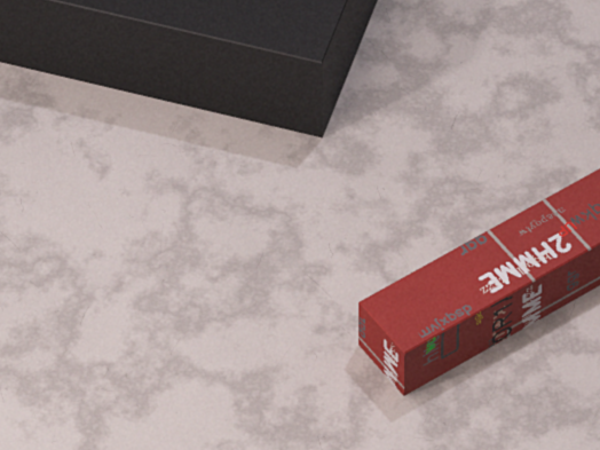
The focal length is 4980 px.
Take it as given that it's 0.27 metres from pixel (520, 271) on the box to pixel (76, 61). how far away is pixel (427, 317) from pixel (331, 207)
0.11 metres.

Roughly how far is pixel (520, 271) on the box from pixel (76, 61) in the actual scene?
0.27 metres.

